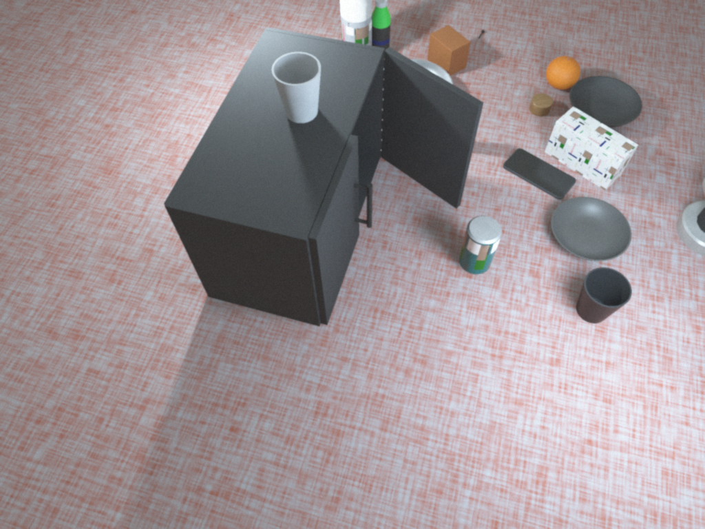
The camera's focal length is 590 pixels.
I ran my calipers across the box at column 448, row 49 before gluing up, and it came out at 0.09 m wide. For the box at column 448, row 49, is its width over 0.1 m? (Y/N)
N
